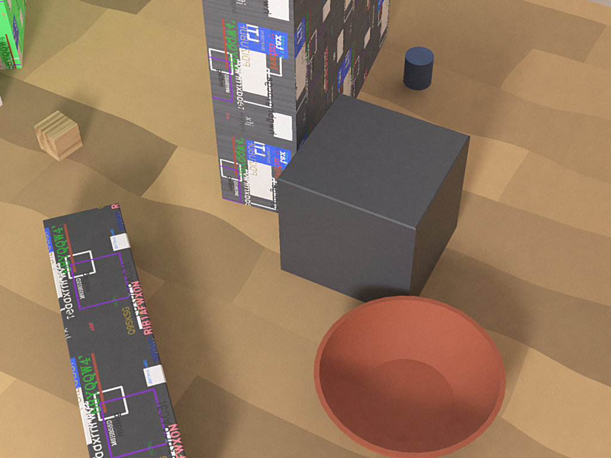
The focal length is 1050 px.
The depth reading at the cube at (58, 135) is 70 centimeters.
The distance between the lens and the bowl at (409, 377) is 59.2 centimeters.
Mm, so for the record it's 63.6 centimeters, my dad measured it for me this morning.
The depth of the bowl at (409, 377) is 63.6 centimeters.
